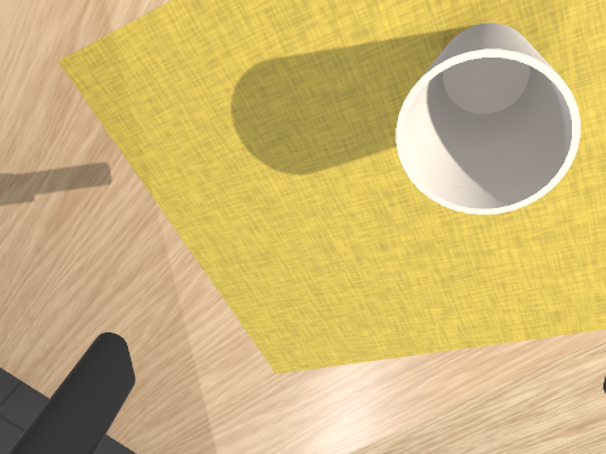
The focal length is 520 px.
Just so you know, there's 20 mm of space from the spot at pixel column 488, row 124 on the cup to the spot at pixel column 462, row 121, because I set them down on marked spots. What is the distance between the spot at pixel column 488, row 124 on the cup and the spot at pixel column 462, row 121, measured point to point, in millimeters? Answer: 20 mm
